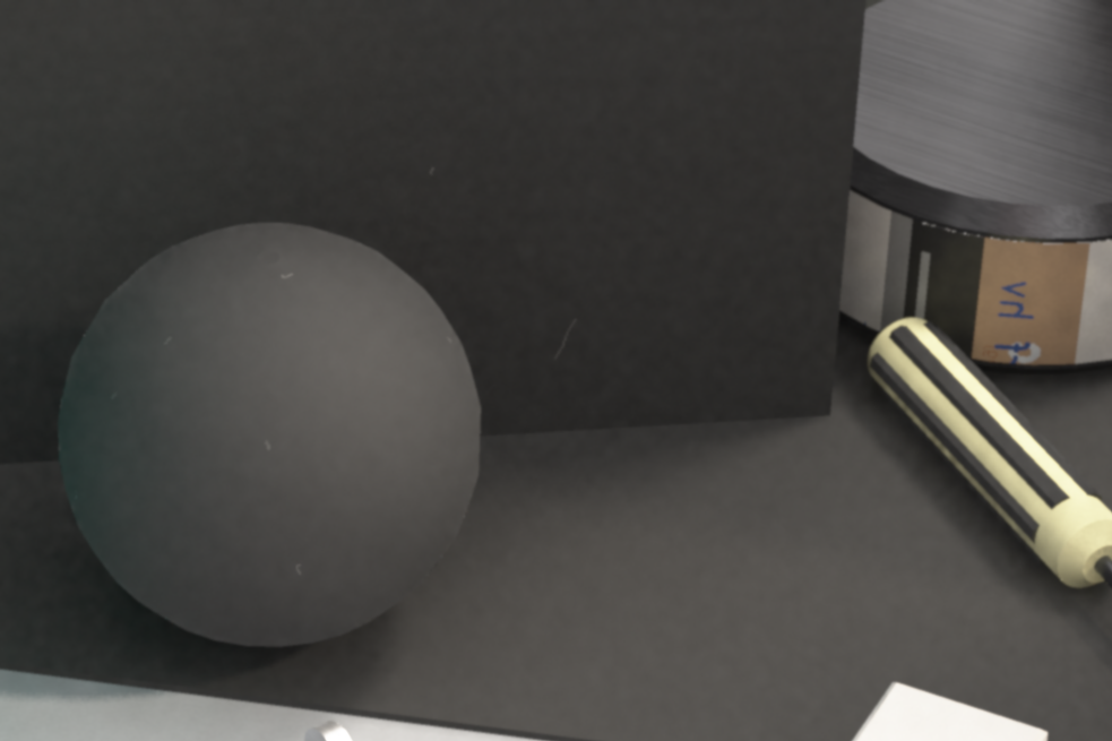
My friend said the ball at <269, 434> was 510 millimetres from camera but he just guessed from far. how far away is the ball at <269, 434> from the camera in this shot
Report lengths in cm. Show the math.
Actual span: about 6.5 cm
Opposite edges: (59, 434), (479, 434)
Span in the image = 479 - 59 = 420 px
Focal length: about 4250 px
Distance = focal length * actual span / span in the image = 4250 * 6.5 / 420 = 65.8 cm
